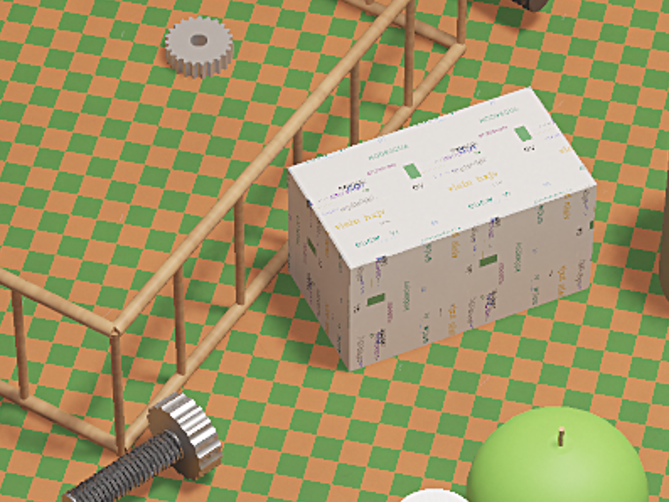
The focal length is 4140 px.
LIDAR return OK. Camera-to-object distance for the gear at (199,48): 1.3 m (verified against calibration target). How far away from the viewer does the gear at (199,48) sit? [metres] You said it's 1.3 m.
